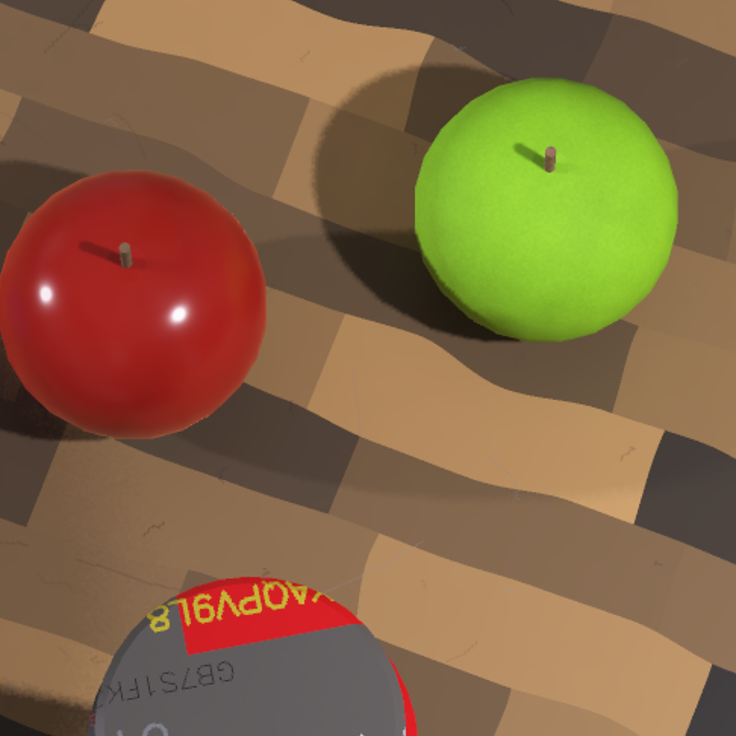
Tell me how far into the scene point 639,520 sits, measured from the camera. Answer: 1240 millimeters
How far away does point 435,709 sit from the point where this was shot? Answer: 1225 millimeters
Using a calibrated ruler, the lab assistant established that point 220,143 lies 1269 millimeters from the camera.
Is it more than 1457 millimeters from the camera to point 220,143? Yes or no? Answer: no
